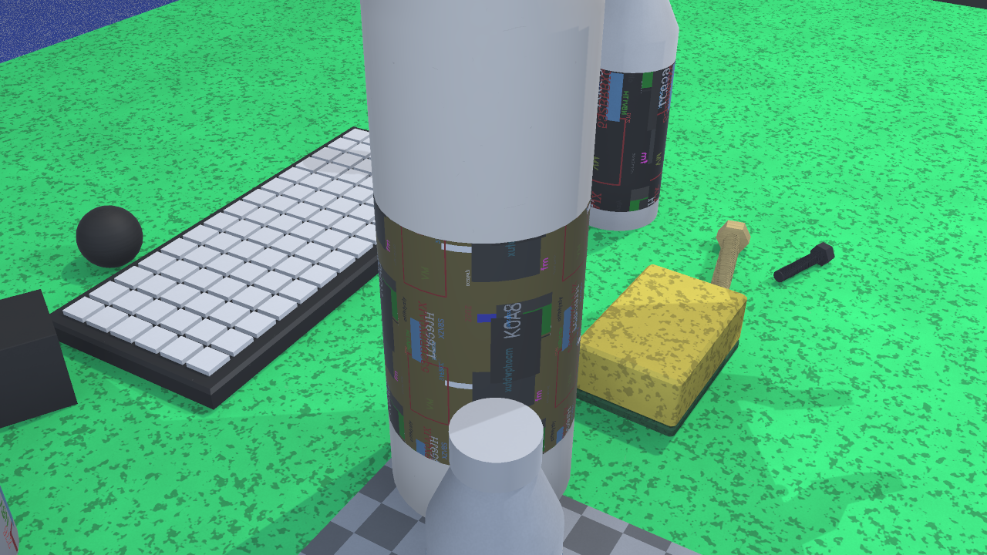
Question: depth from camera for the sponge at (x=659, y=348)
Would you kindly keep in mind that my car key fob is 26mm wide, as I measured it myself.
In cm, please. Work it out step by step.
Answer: True span ≈ 7.4 cm
Endpoints: (597, 320), (720, 371)
Span in pixels = √((720 - 597)² + (371 - 320)²) = 133 px
Focal length ≈ 970 px
Distance from the camera = focal length × true span / span in pixels = 970 × 7.4 / 133 = 54.0 cm
